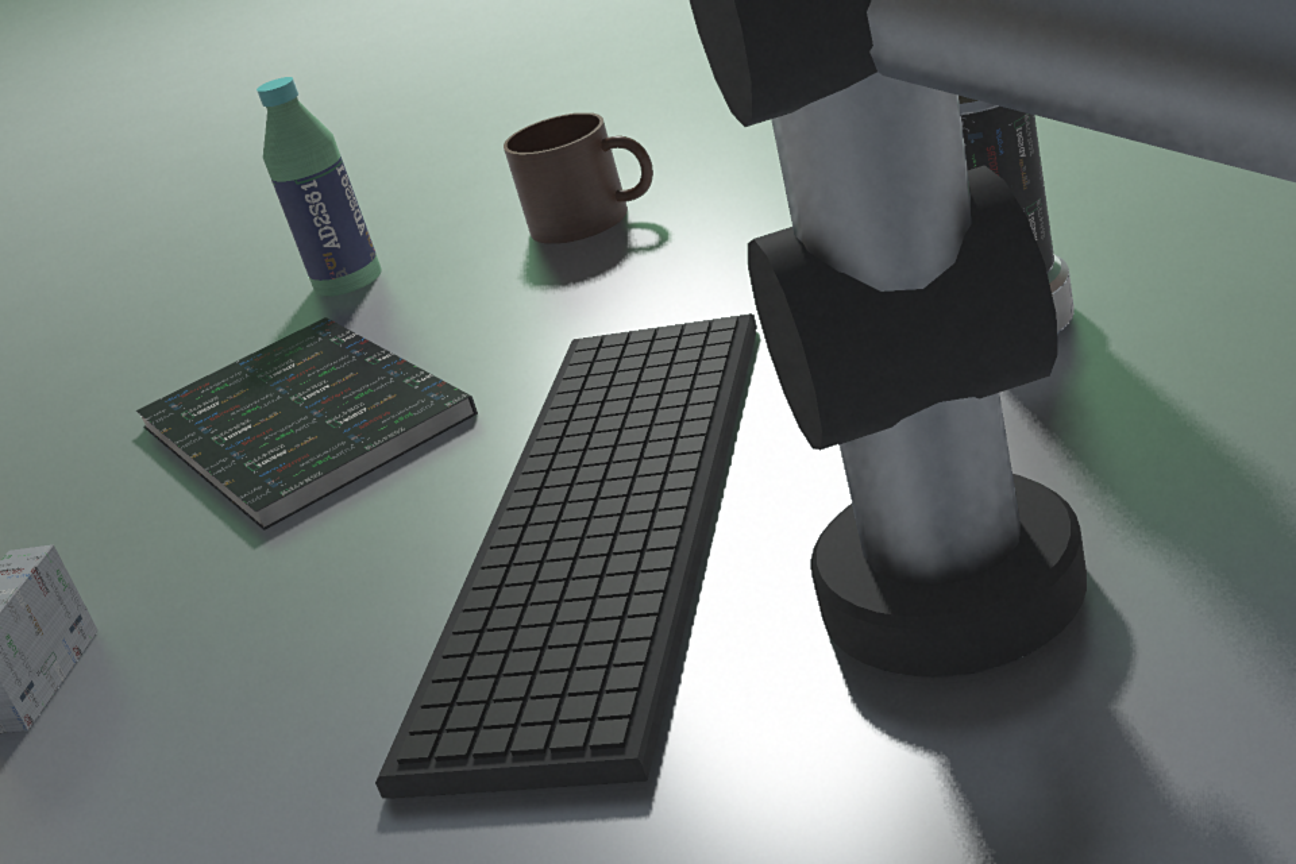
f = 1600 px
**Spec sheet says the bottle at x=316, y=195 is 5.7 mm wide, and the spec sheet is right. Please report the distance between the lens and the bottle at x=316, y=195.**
About 128.3 cm

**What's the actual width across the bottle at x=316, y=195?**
5.7 mm can't be right. It looks like about 5.7 cm.

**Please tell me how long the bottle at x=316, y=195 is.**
About 17.8 cm

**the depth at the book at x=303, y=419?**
About 109.9 cm

